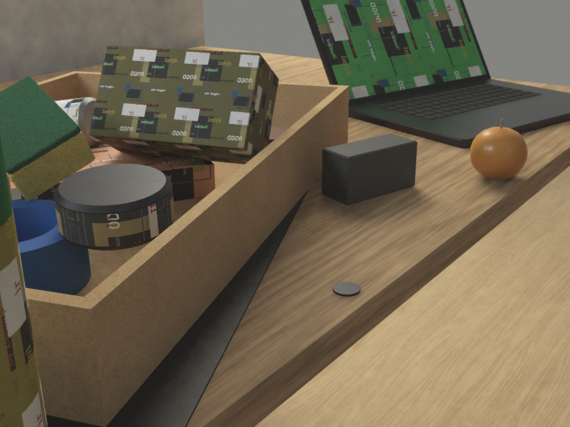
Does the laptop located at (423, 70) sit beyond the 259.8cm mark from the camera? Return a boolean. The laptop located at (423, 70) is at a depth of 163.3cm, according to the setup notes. False.
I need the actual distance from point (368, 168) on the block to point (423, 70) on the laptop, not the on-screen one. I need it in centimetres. Approximately 71.6cm.
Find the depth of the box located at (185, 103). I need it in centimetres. Approximately 94cm.
